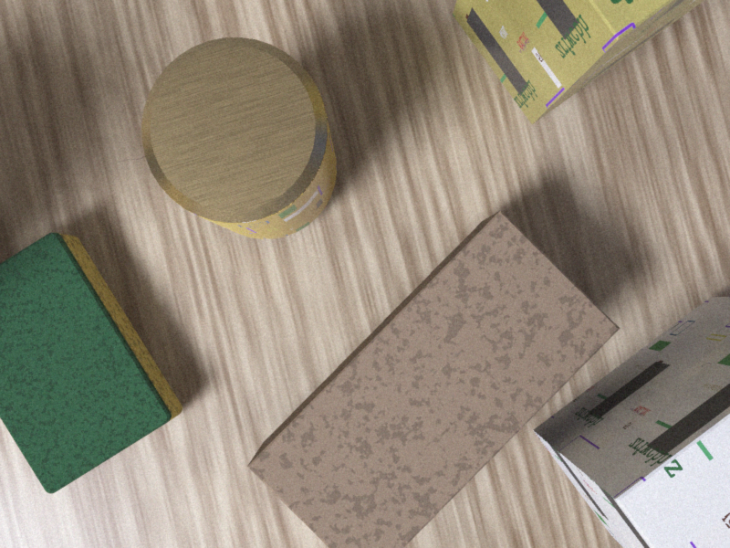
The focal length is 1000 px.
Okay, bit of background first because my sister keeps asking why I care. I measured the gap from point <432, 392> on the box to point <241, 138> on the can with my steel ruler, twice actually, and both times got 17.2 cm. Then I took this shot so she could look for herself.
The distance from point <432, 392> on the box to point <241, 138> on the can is 17.2 cm.
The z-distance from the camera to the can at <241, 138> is 45.8 cm.
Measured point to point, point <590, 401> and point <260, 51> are 28.1 cm apart.
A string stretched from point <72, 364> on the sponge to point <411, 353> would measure 19.7 cm.
